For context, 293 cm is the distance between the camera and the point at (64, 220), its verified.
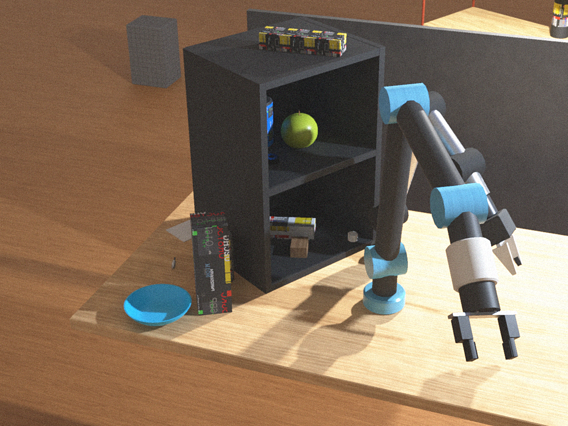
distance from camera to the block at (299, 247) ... 169 cm
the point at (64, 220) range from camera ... 293 cm
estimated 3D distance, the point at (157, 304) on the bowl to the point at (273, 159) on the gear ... 32 cm
